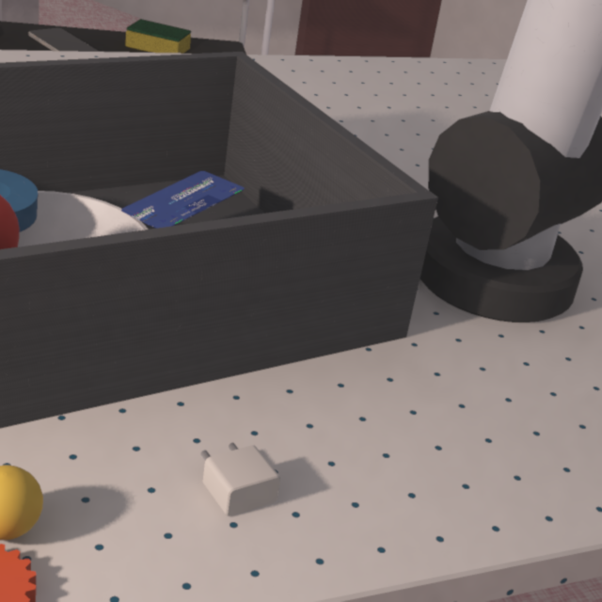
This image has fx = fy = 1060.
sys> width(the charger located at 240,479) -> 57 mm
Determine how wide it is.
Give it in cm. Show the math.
Real size ≈ 5.7 cm (from the question)
Answer: 5.7 cm
